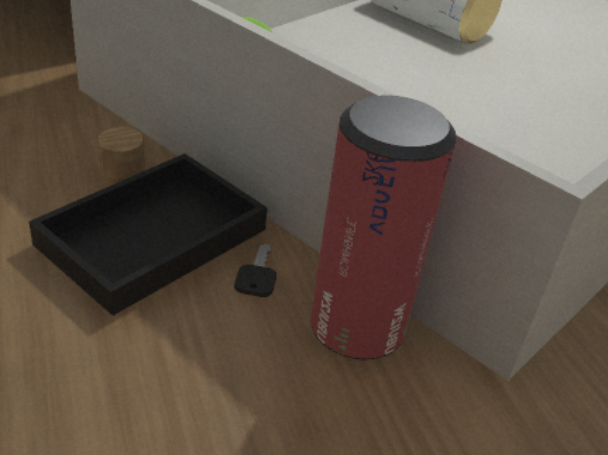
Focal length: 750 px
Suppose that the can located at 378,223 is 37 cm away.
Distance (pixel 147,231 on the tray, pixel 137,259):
2.9 cm
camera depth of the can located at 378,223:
37 cm
